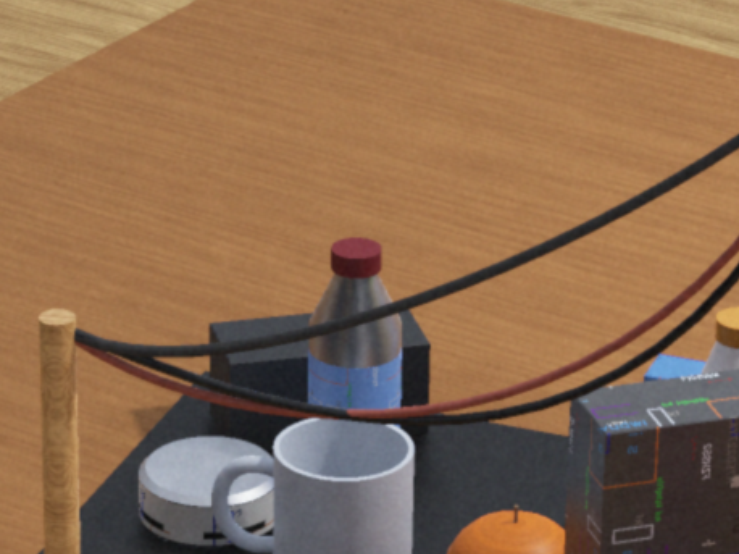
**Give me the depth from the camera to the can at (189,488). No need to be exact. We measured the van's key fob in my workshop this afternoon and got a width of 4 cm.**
234 cm

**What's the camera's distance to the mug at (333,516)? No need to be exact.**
225 cm

